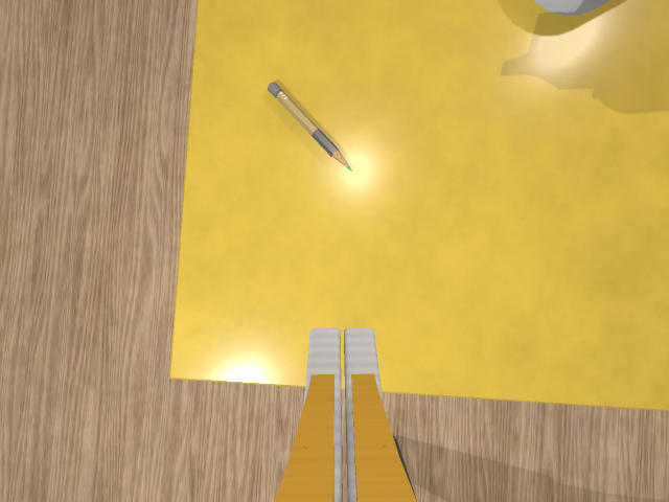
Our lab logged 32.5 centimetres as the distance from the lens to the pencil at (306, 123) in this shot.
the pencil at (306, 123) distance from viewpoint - 32.5 centimetres
